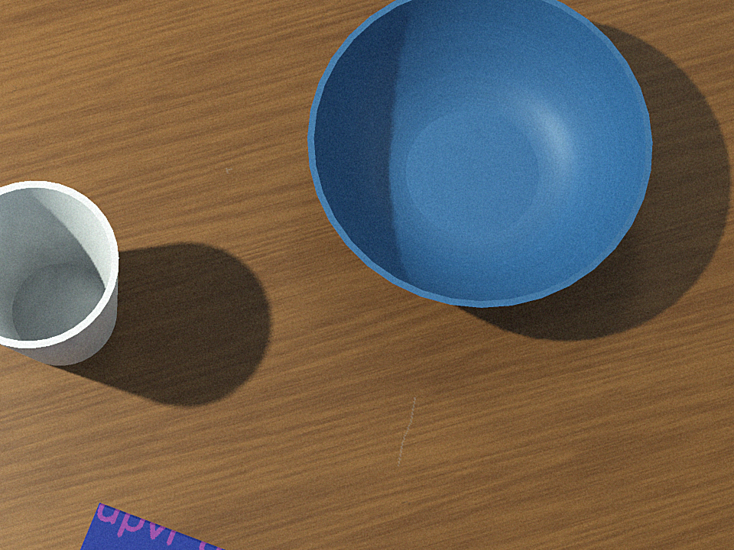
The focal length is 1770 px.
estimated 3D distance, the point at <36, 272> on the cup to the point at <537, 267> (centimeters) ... 23
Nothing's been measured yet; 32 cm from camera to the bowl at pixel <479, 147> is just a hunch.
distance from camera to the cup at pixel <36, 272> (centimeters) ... 83
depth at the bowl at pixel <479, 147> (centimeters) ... 85
